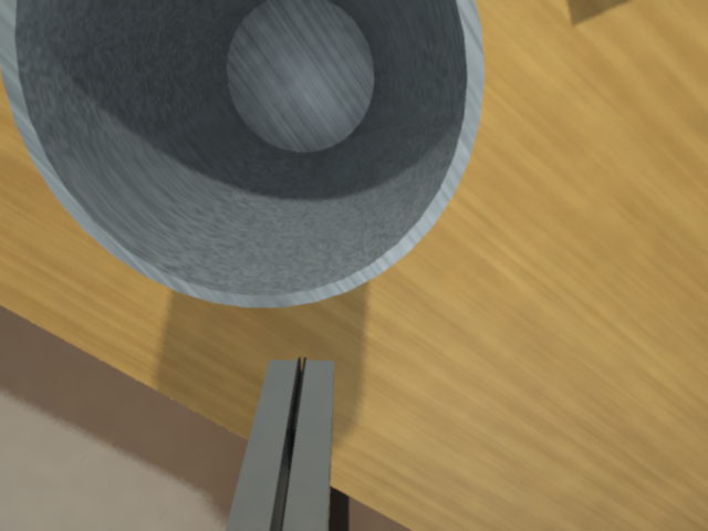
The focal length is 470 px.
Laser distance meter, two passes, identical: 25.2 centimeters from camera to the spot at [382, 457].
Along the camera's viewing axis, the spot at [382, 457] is 25.2 centimeters out.
